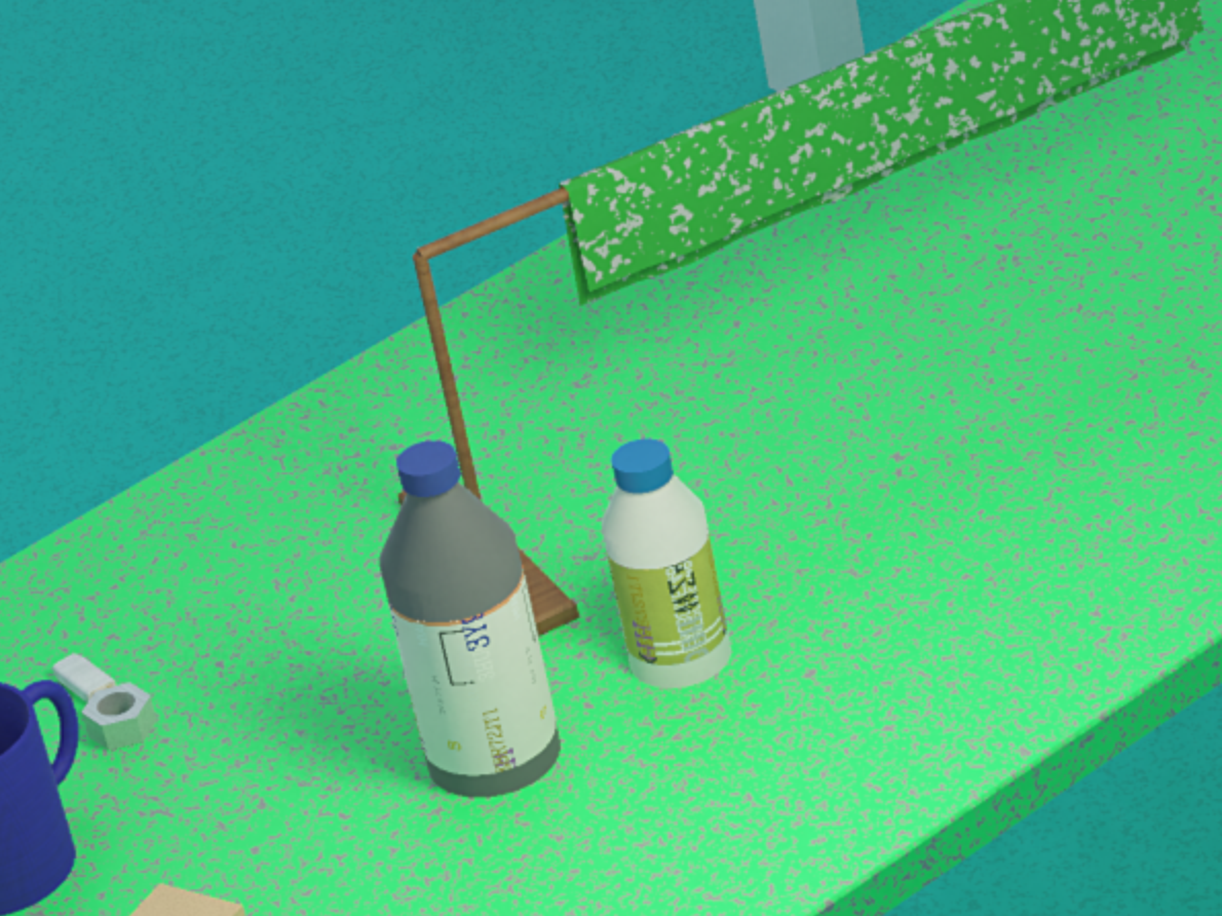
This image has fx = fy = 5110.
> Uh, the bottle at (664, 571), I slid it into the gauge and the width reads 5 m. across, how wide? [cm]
5 m can't be right. It looks like about 5cm.
